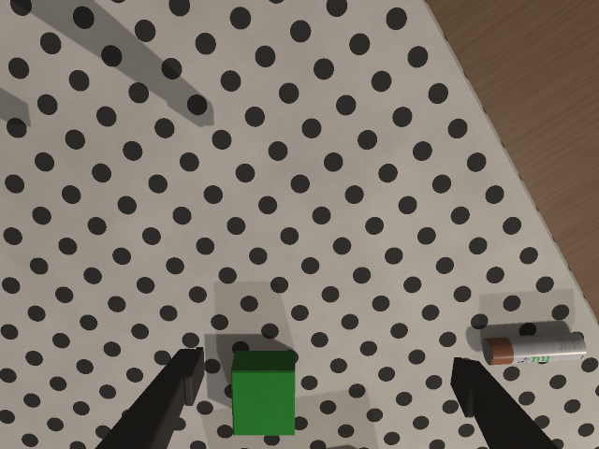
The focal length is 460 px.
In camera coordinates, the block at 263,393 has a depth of 24 cm.
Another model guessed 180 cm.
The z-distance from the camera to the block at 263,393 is 24 cm.
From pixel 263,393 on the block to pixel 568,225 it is 83 cm.
